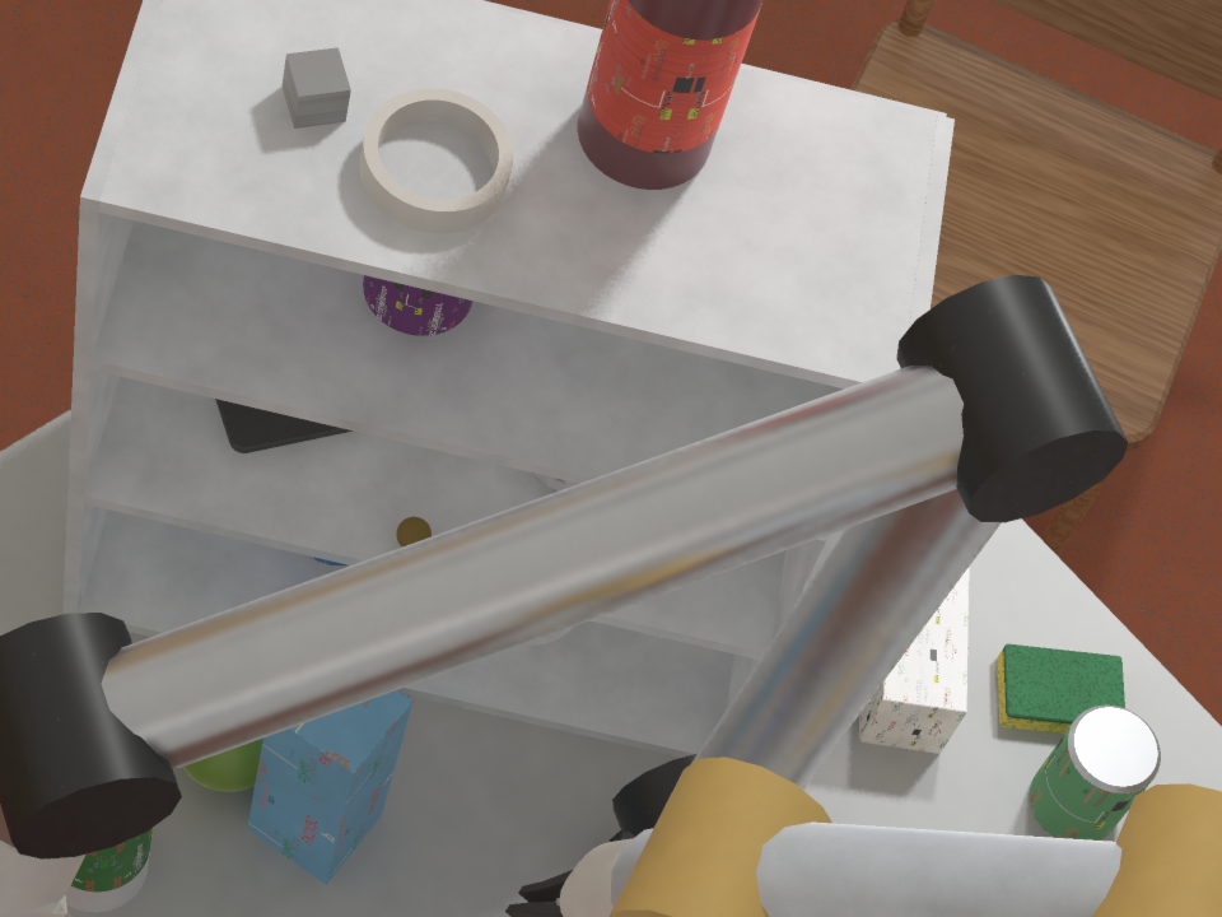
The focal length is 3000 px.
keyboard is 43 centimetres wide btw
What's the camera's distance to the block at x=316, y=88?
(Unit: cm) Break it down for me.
Actual size ≈ 4.1 cm
Endpoints: (284, 92), (348, 83)
Size in the image = √((348 - 284)² + (92 - 83)²) = 65 px
Distance from the camera = focal length × actual size / size in the image = 3000 × 4.1 / 65 = 189.2 cm
